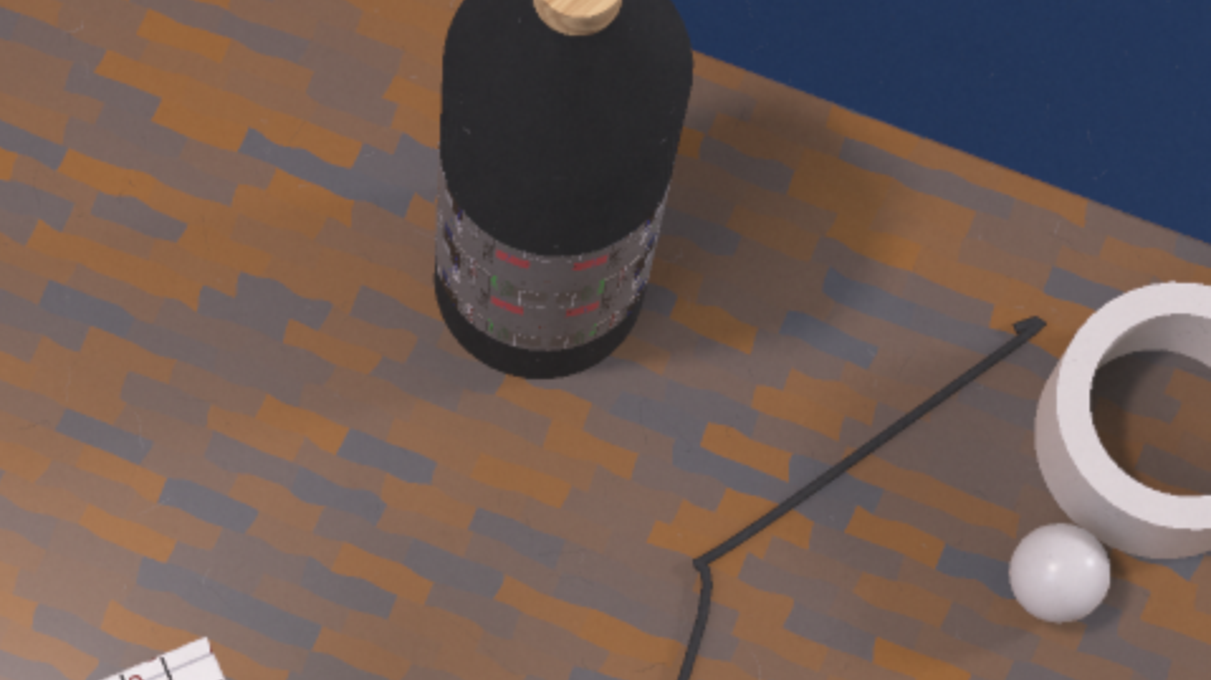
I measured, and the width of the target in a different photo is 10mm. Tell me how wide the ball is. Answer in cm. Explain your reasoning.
Depth ≈ 137.5 cm
Edge pixels: (1010, 572), (1108, 572)
Apparent size = 1108 - 1010 = 98 px
Focal length ≈ 3460 px
Real size = depth × apparent size / focal length = 137.5 × 98 / 3460 = 3.9 cm
